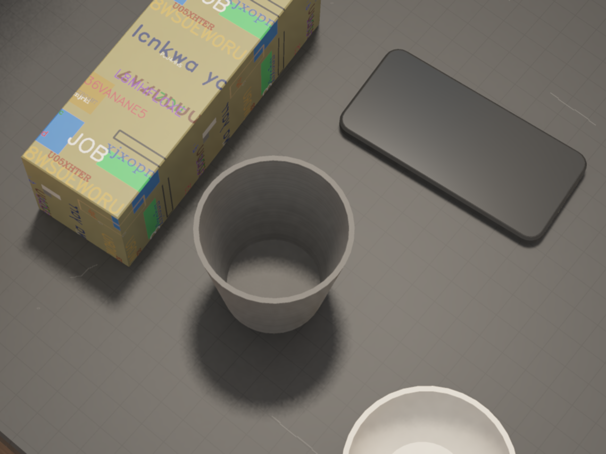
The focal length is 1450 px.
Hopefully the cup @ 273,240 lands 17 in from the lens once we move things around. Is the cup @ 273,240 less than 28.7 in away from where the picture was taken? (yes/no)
No.
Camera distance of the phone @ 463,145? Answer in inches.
35.4 in.
